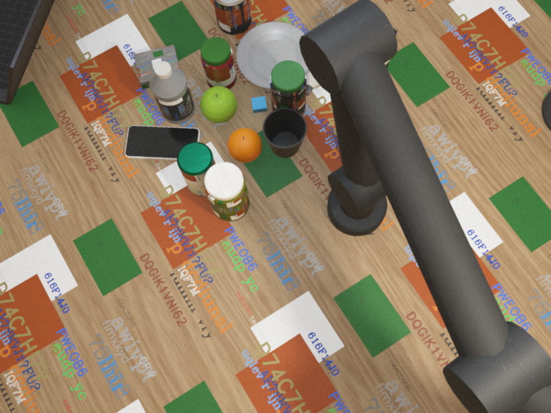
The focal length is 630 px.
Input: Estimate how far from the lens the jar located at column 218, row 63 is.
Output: About 1.199 m.
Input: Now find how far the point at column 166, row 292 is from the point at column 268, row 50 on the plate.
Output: About 0.547 m.
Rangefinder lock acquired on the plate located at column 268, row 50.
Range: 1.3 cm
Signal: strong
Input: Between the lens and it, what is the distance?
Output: 1.3 cm can't be right. It looks like about 1.328 m.
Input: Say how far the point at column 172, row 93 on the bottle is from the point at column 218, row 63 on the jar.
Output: About 0.107 m.
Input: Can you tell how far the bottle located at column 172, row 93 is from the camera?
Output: About 1.174 m.
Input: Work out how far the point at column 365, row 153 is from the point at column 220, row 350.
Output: About 0.458 m.
